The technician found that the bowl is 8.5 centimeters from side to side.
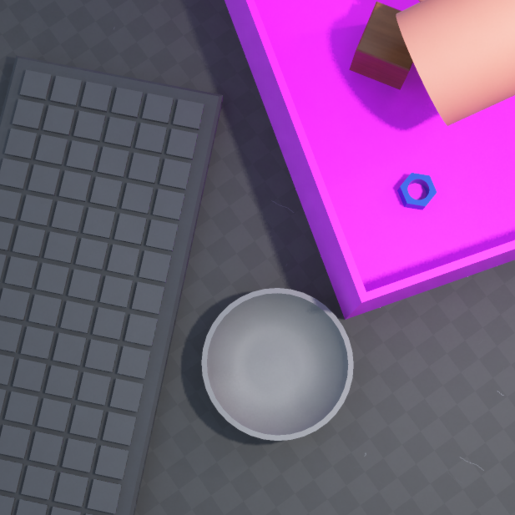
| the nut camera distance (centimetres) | 60.1 |
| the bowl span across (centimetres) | 8.5 |
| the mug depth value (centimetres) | 51.2 |
